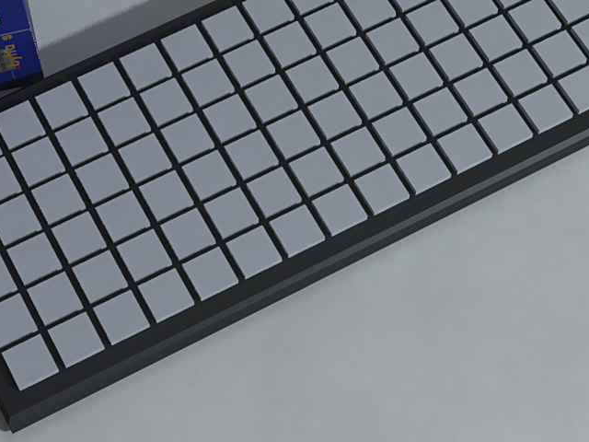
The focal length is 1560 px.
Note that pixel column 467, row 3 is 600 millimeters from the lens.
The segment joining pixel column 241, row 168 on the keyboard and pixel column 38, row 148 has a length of 75 millimeters.
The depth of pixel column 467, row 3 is 600 millimeters.
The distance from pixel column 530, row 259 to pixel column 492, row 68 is 75 millimeters.
